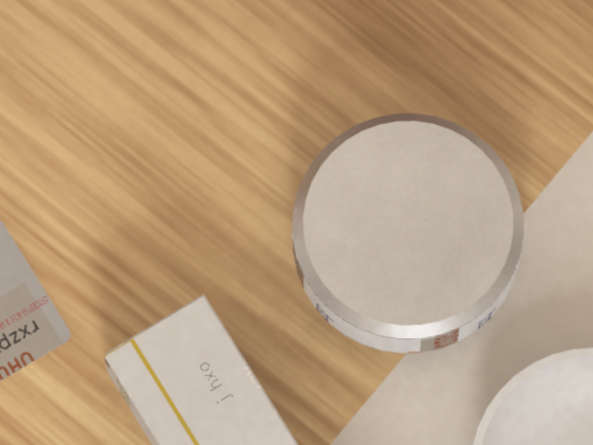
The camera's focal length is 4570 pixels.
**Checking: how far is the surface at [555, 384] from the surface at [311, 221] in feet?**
They're about 0.4 feet apart.

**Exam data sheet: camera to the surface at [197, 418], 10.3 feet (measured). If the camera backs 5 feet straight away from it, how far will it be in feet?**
Going by the figure you gave, it's 15.3 feet.

